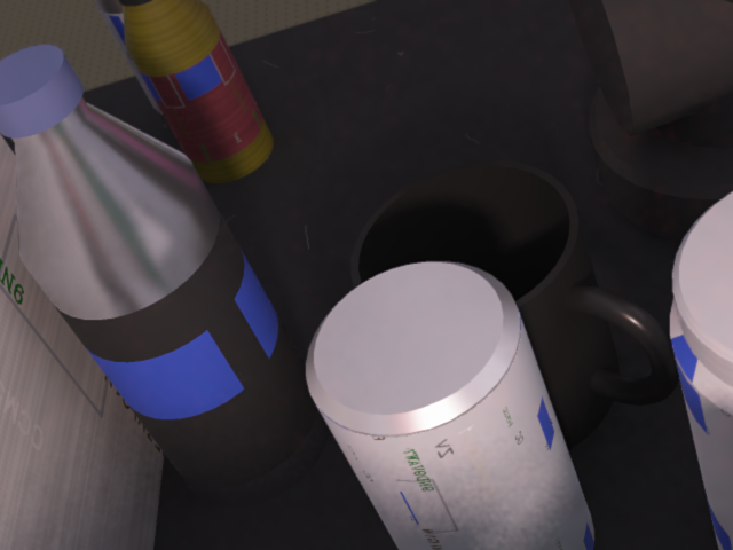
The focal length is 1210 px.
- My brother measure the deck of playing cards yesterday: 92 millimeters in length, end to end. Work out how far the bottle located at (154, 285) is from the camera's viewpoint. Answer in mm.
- Close to 406 millimeters.
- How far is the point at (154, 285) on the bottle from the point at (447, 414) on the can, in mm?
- Straight line: 123 millimeters.
